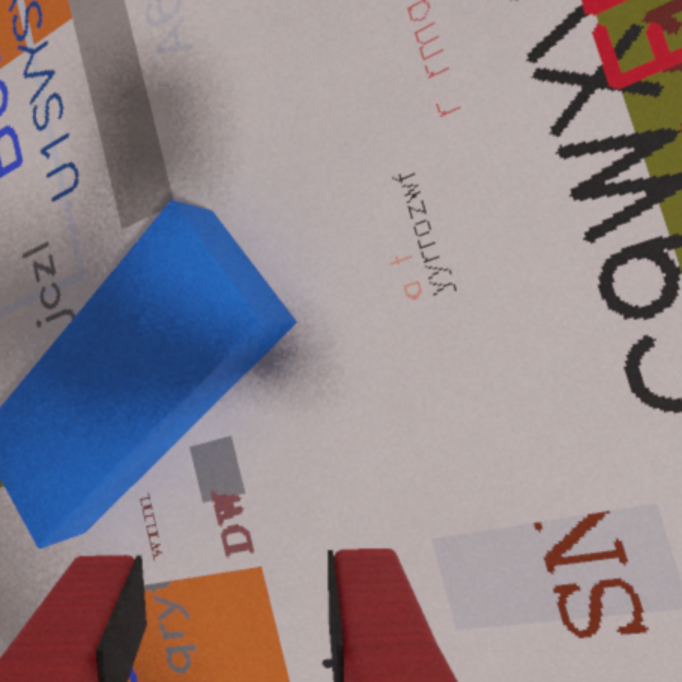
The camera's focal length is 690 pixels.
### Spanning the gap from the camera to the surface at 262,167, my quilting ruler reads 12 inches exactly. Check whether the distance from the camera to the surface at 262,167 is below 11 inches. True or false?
false

